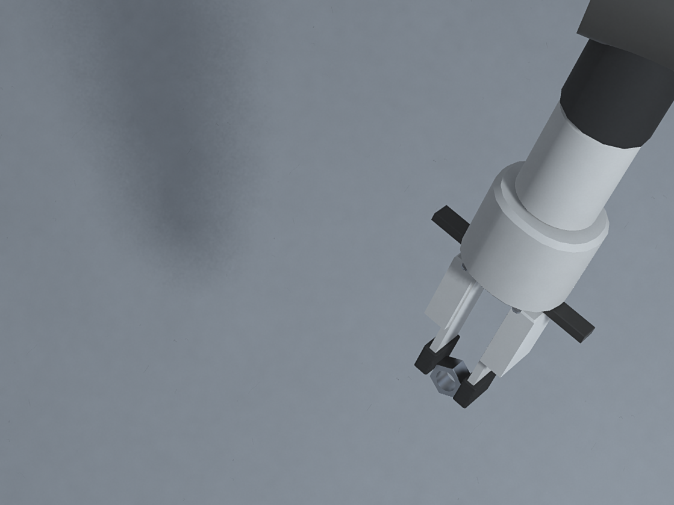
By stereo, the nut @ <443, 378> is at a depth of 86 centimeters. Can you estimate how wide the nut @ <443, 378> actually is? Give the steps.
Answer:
Depth = 86.0 cm, as given
Edges: (435, 365), (461, 383)
Size in the image = sqrt((461 - 435)^2 + (383 - 365)^2) = 32 px
Focal length: about 1490 px
Physical size = depth * size in the image / focal length = 86.0 * 32 / 1490 = 1.8 cm
